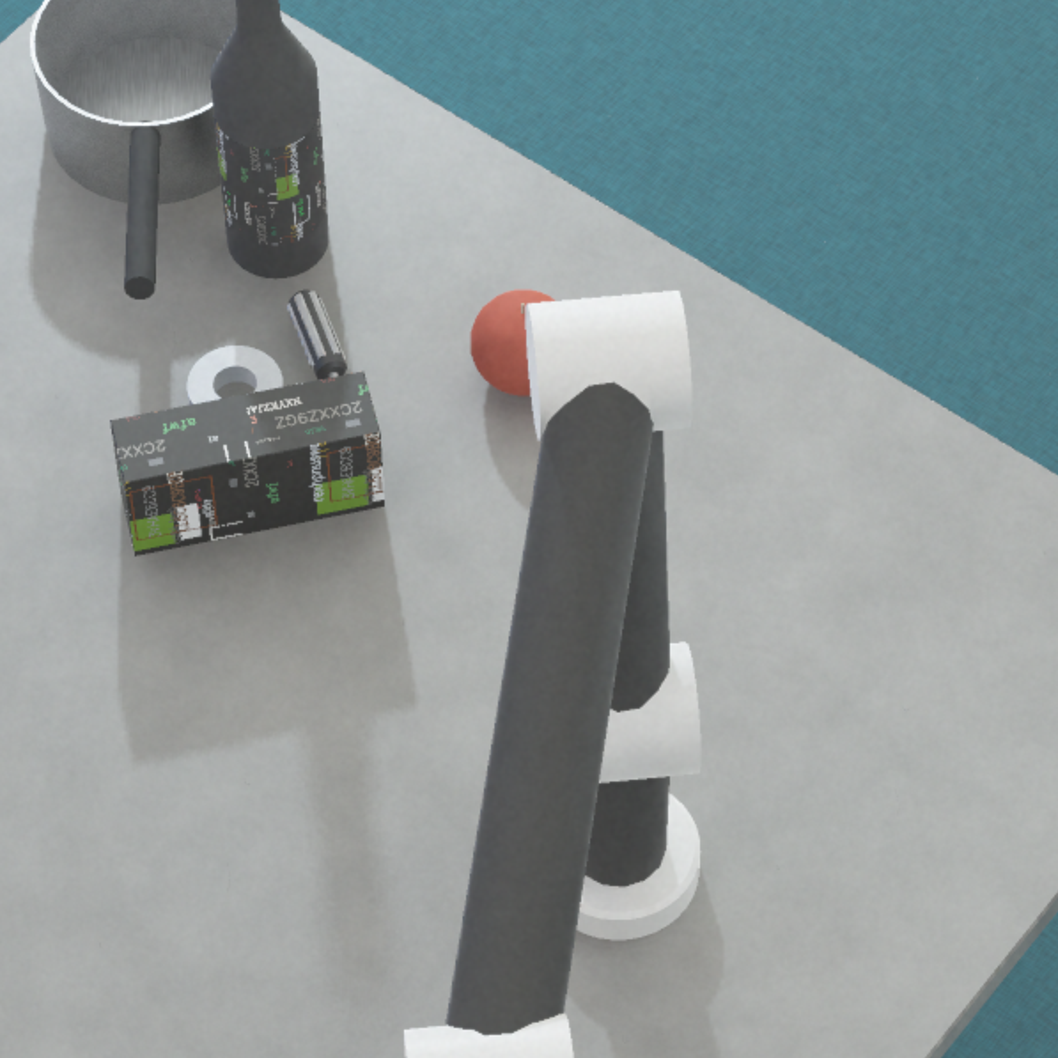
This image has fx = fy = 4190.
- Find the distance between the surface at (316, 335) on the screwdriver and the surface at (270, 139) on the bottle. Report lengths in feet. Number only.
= 0.5
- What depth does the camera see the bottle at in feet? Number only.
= 9.7
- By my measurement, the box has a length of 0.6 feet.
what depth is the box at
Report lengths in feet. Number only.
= 9.5
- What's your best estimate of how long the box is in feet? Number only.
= 0.6
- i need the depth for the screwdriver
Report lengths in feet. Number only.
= 10
